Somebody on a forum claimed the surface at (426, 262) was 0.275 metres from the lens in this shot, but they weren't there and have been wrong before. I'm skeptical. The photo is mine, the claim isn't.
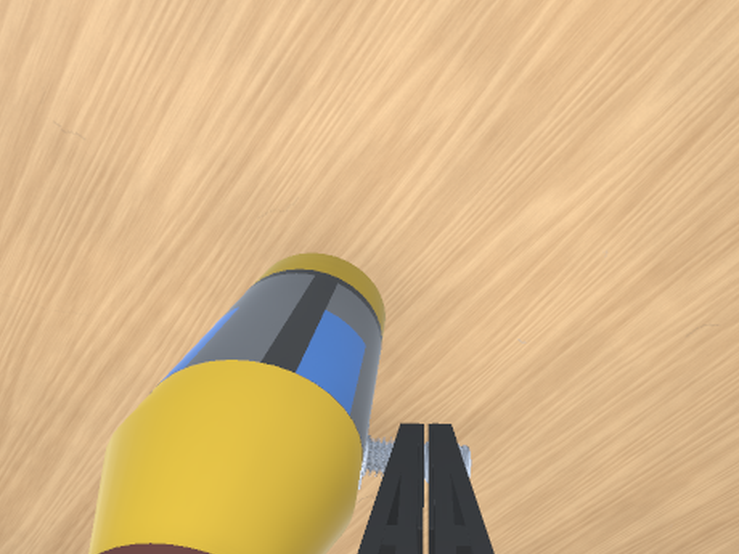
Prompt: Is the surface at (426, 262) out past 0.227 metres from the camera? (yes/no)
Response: No

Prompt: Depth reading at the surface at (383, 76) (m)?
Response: The surface at (383, 76) sits about 0.113 metres away.

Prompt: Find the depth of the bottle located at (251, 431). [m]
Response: The camera is 0.069 metres from the bottle located at (251, 431).

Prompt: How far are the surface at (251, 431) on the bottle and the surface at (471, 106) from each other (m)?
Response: ~0.102 metres

